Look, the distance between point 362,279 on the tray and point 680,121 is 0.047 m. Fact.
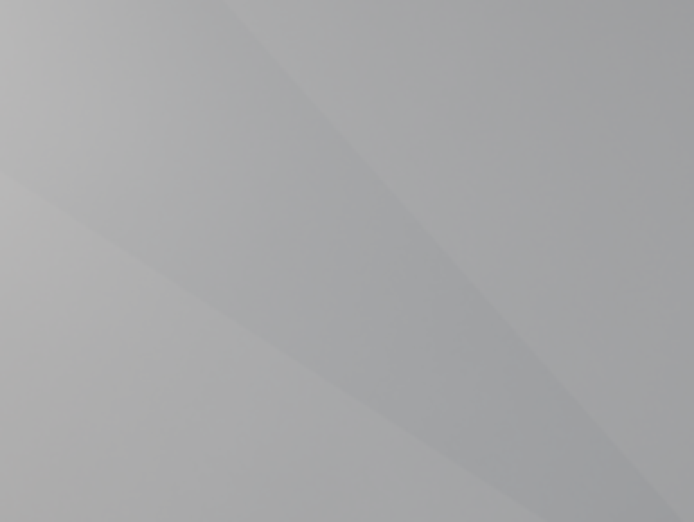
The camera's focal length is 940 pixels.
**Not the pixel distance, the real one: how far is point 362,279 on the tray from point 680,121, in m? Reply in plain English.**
The distance from point 362,279 on the tray to point 680,121 is 0.047 m.

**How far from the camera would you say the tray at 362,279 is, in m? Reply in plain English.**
Seen from the camera, the tray at 362,279 lies at a depth of 0.12 m.

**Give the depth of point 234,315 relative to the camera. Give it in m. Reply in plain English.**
The distance from the camera to point 234,315 is 0.12 m.

